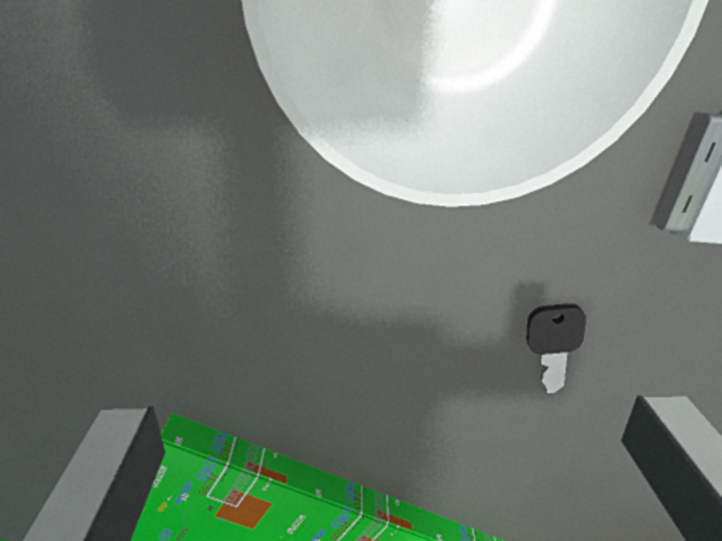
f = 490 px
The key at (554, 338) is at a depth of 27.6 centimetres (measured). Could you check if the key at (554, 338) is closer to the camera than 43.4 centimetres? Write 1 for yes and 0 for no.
1
